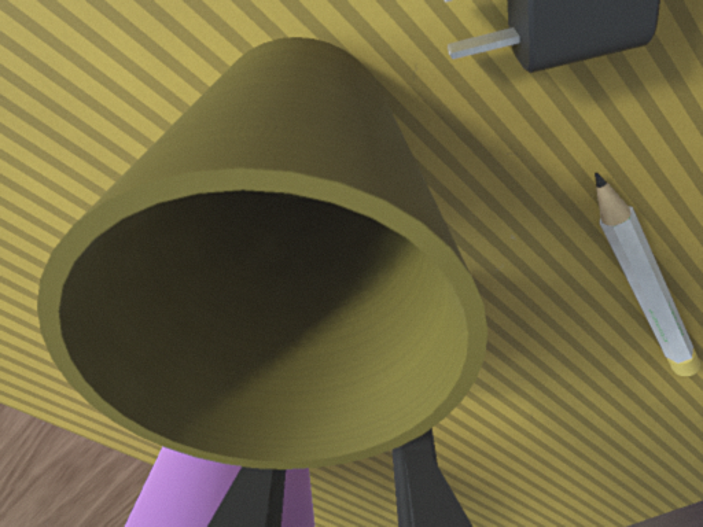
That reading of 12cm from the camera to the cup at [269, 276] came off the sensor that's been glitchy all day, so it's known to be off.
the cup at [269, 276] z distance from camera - 14cm
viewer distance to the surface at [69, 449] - 26cm
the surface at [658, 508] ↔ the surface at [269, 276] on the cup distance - 29cm
